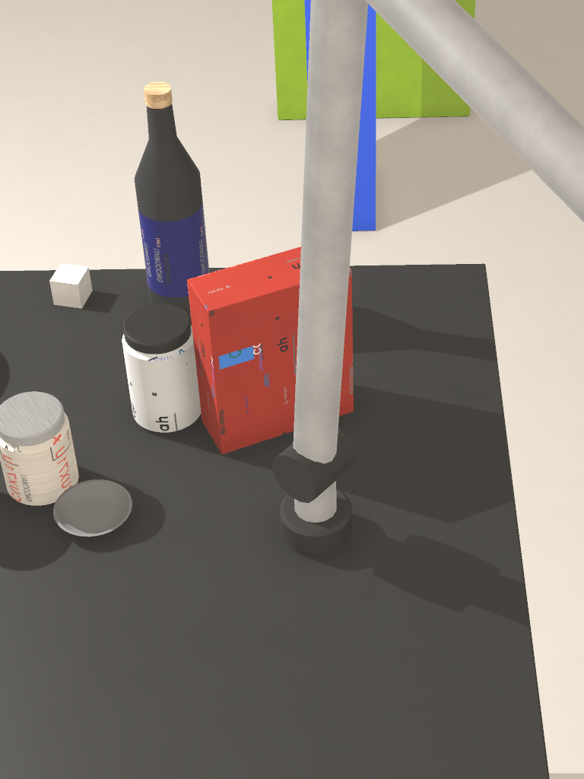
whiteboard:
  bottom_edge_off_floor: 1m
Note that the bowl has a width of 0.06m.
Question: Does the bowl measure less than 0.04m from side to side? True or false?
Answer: false

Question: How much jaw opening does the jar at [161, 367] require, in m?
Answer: 0.06

